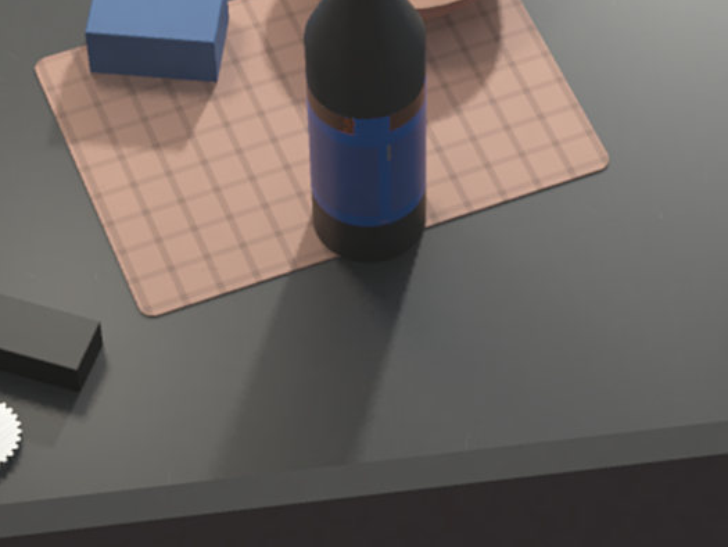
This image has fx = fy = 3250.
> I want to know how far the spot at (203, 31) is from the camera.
2.2m
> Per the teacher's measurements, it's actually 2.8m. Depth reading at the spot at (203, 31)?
2.8m
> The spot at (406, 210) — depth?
2.68m
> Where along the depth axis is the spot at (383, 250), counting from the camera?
2.71m
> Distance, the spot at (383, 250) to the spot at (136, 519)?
0.62m
